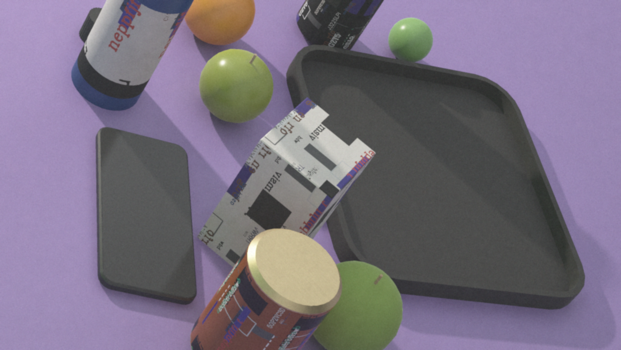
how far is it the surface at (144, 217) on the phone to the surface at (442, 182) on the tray 32 cm.
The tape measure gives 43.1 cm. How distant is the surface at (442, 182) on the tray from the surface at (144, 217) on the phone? 43.1 cm.
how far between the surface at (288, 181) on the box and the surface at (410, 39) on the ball 48.6 cm.
